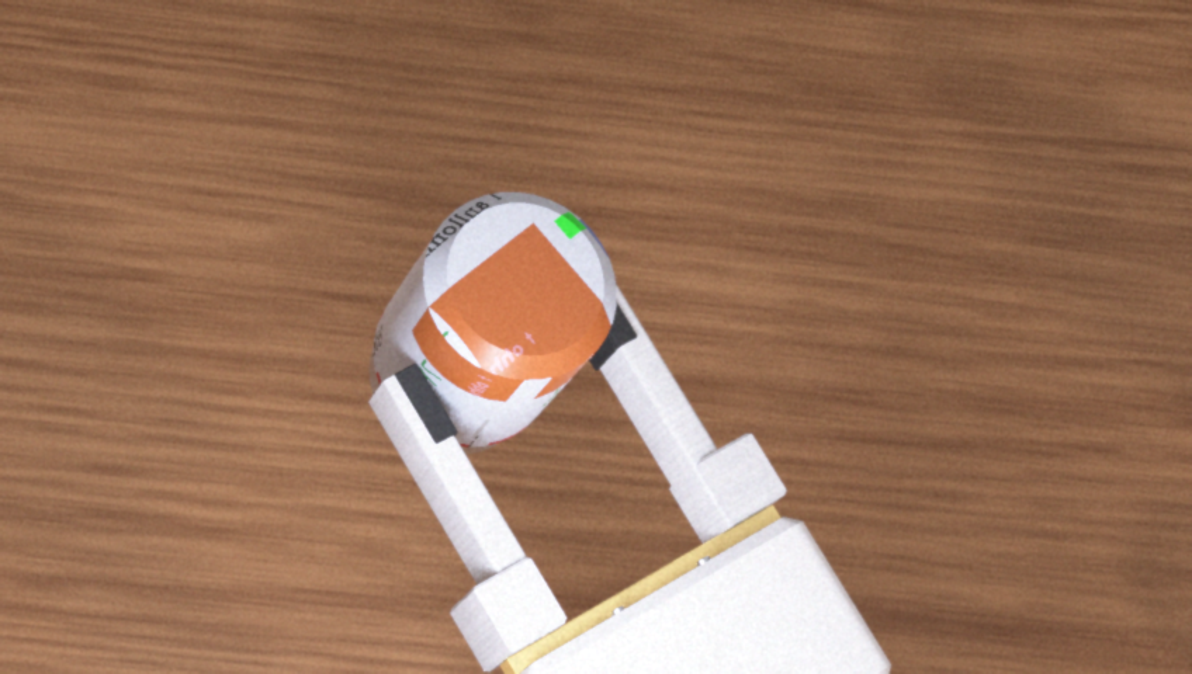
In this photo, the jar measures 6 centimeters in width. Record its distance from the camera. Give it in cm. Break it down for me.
Physical span ≈ 6.0 cm (as stated)
Edges: (415, 265), (575, 372)
Span in the image = sqrt((575 - 415)^2 + (372 - 265)^2) = 192 px
Focal length ≈ 2620 px
Distance = focal length * physical span / span in the image = 2620 * 6.0 / 192 = 81.9 cm
